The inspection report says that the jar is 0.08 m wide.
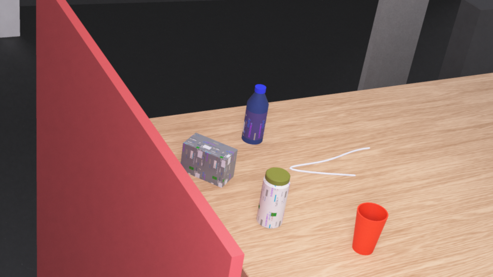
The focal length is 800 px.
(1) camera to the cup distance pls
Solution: 2.38 m
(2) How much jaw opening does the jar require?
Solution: 0.08 m
